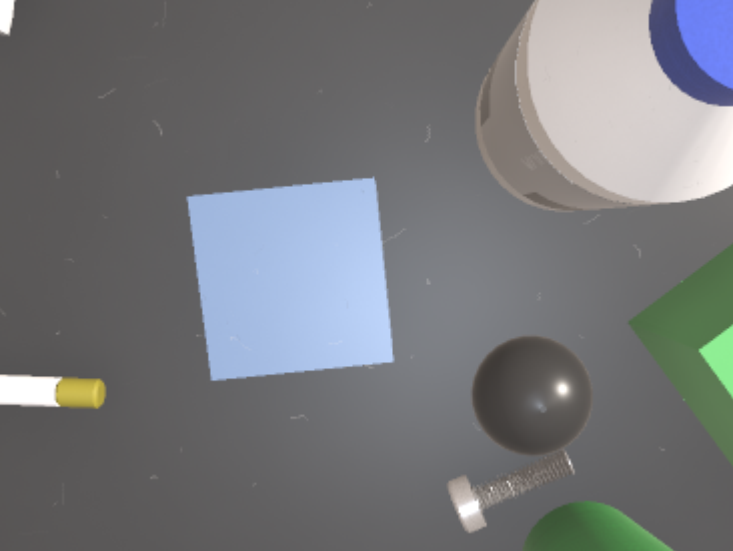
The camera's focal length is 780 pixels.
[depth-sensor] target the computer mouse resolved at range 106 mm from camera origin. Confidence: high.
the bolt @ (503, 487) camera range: 266 mm
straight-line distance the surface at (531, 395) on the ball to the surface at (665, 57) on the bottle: 125 mm
